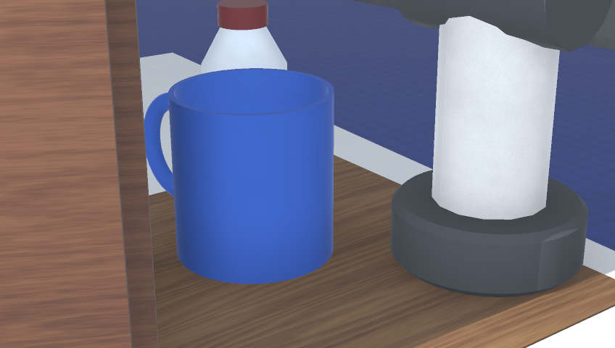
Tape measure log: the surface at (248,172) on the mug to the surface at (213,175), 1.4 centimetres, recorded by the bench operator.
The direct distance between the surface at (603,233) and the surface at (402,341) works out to 128.9 centimetres.
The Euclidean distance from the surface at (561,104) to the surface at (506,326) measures 190.9 centimetres.
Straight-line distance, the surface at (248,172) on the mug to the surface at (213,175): 1.4 centimetres.
